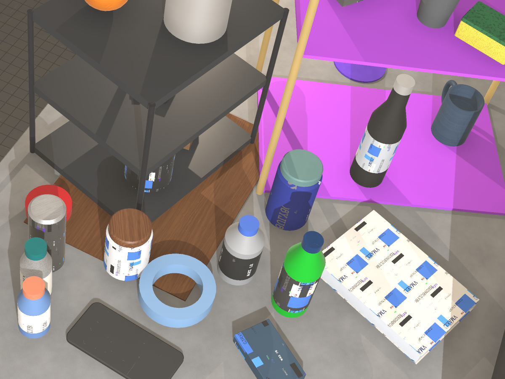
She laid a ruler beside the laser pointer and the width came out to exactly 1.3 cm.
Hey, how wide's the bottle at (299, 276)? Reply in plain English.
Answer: The physical width of the bottle at (299, 276) comes out to 6 cm.
